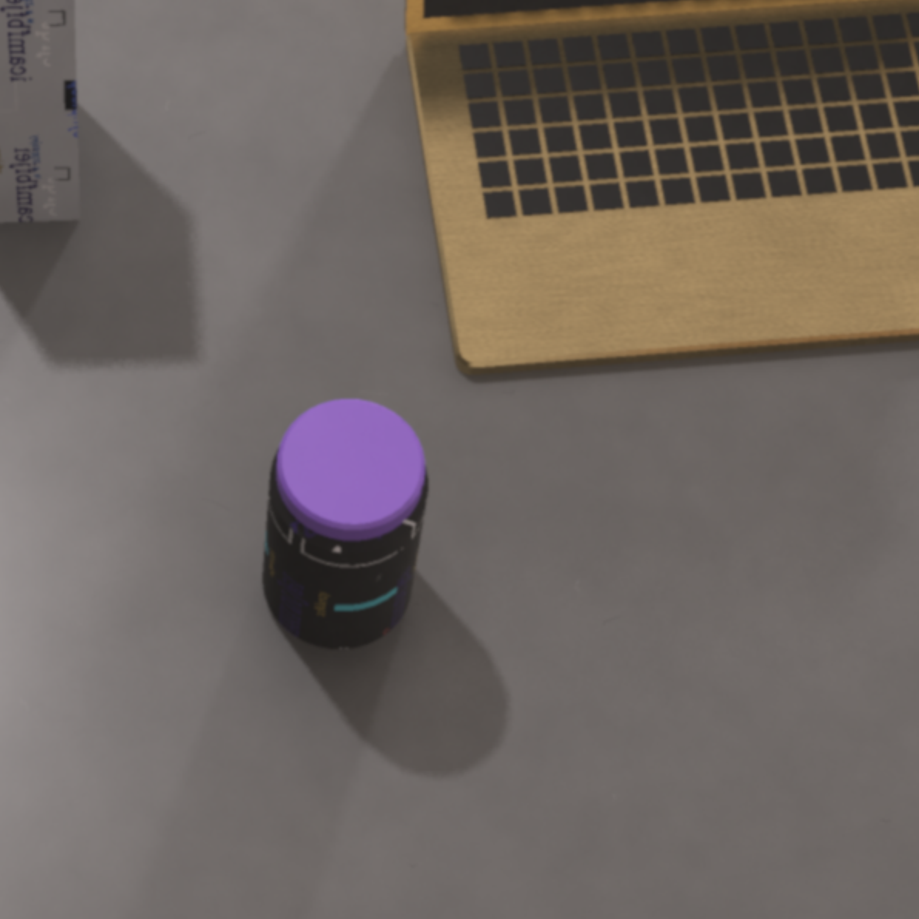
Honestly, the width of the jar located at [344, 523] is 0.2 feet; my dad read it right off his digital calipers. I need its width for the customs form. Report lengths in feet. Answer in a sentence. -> The stated value is 0.2 feet.
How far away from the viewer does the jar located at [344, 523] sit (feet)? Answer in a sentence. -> It's 4.3 feet away.
